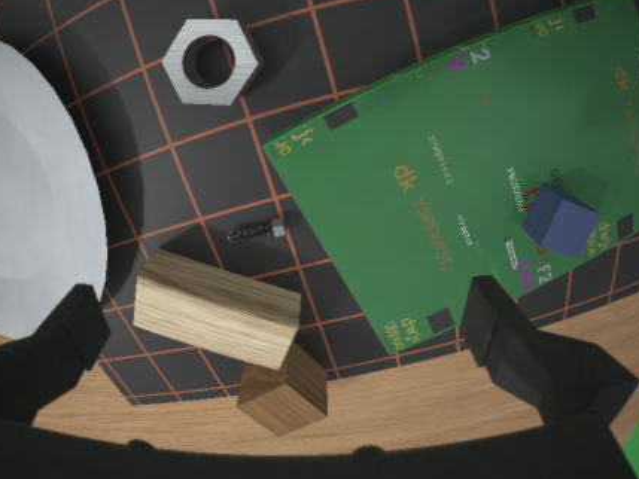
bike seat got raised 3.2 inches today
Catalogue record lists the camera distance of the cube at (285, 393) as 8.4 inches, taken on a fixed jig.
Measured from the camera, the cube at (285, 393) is 8.4 inches away.
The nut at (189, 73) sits 6.2 inches from the camera.
